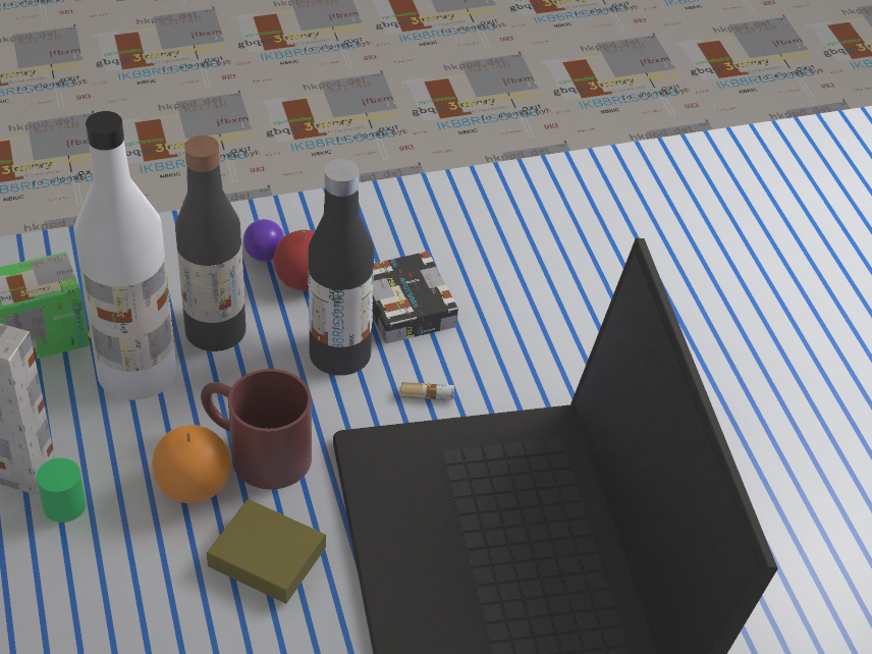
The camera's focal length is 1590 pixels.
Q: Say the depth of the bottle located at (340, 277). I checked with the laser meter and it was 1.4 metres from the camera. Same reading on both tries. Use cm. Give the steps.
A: Depth = 140.0 cm (given)
So the depth is 140.0 cm.
